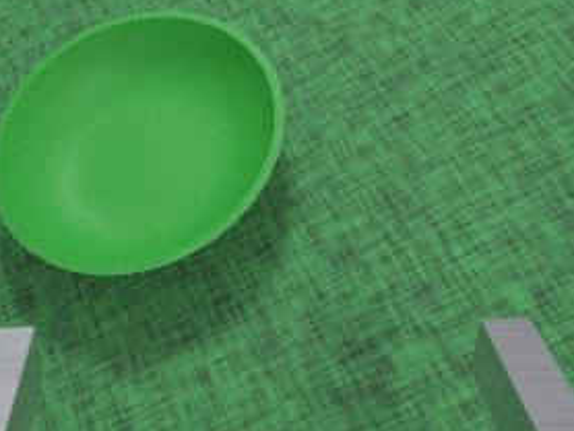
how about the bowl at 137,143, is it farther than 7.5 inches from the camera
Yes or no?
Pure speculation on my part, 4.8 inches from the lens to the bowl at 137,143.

yes

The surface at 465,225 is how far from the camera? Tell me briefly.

Its depth is about 9.1 inches.

